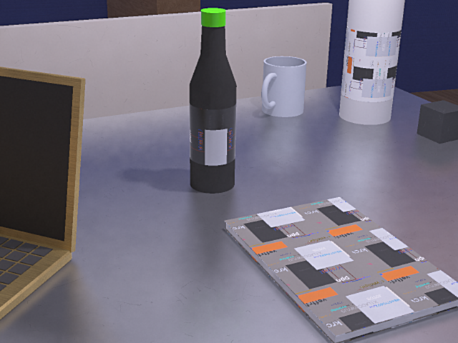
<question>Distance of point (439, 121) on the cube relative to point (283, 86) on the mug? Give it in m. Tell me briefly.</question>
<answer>About 0.26 metres apart.</answer>
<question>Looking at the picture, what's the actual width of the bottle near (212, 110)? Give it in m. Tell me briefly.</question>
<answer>Close to 0.057 metres.</answer>
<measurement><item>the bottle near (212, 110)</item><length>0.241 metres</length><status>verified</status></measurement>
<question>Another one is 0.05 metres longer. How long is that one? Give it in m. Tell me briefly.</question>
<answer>That comes to 0.291 metres.</answer>
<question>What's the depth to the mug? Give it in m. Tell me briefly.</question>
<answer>1.172 metres from the camera.</answer>
